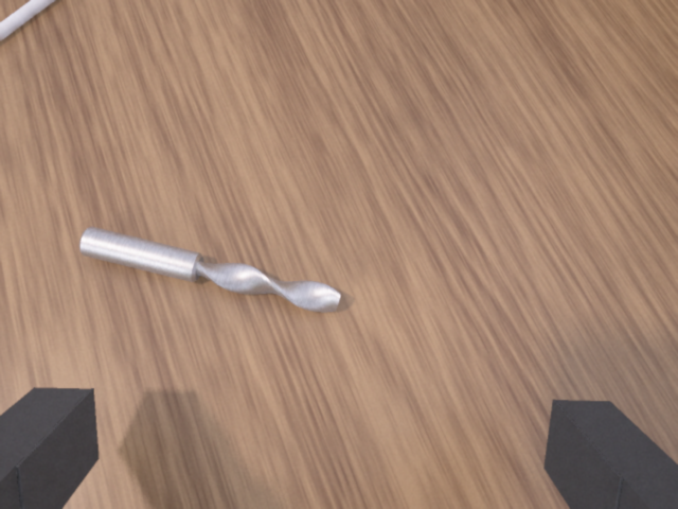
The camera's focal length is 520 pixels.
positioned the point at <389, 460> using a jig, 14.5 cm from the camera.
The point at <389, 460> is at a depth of 14.5 cm.
